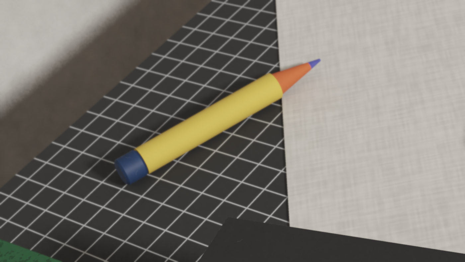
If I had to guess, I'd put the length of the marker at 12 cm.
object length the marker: 10.9 cm.
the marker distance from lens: 54 cm.
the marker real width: 1.3 cm.
